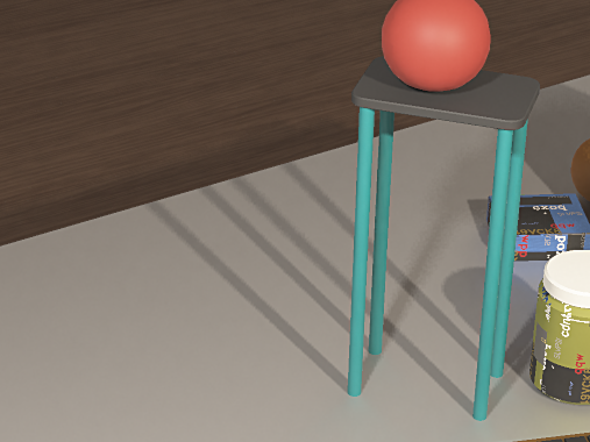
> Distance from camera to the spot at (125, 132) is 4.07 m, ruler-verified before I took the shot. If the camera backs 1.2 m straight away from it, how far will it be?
5.27 m
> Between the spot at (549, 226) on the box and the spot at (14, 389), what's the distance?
0.64 m
